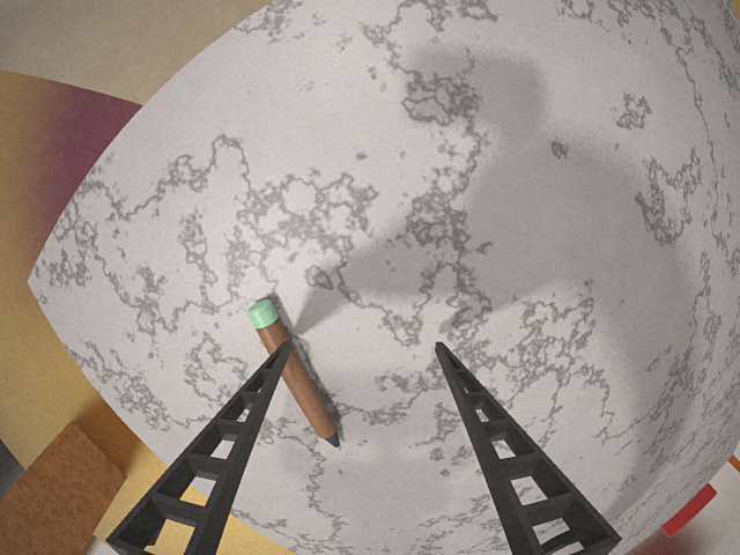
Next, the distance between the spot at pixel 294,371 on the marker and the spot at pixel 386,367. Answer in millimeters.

About 52 mm.

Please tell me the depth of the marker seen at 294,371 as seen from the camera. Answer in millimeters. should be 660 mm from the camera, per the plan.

About 158 mm.

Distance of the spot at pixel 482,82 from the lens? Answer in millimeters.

About 132 mm.

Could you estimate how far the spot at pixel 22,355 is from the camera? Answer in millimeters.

About 1063 mm.

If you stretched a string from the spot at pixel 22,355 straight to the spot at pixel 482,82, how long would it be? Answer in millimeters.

About 2498 mm.

